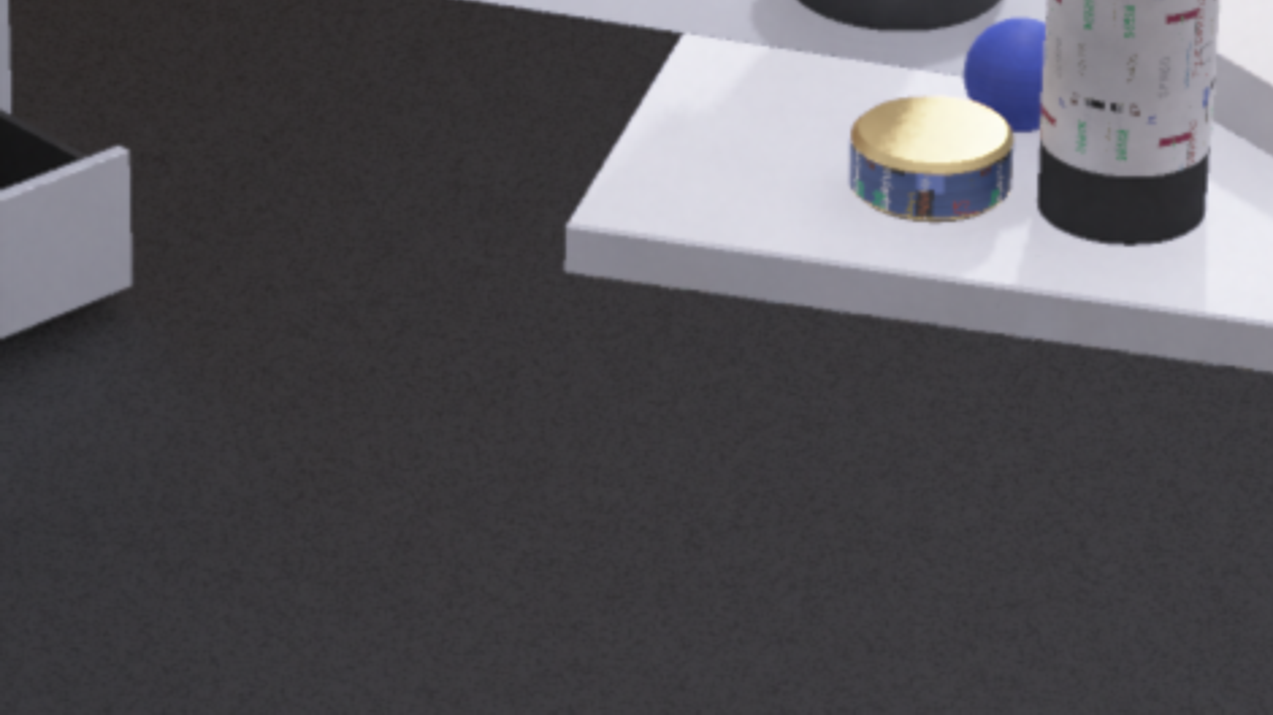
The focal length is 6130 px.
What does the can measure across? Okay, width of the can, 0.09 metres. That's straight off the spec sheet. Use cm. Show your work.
Physical size = 9.0 cm (from the question)
There's nothing to calculate: the width is 9.0 cm.
